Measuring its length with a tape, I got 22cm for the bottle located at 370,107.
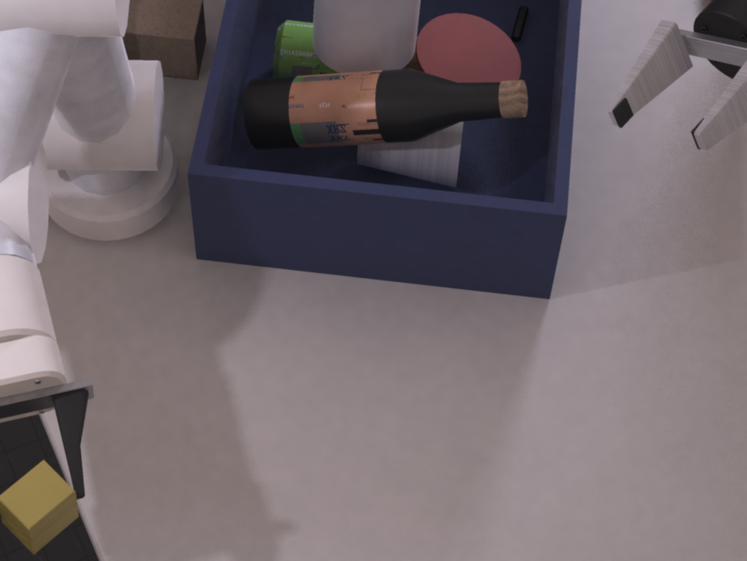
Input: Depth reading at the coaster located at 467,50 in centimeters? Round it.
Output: The depth is 139cm.
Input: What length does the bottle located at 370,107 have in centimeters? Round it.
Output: It's 22cm, as stated.
